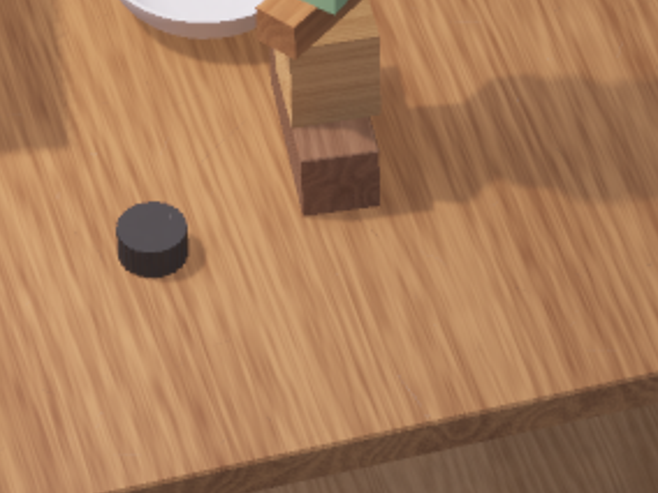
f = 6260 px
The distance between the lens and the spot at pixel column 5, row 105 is 4.06 metres.
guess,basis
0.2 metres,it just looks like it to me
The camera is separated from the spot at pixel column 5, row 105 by 4.06 metres.
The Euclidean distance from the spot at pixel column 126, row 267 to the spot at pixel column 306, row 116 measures 0.15 metres.
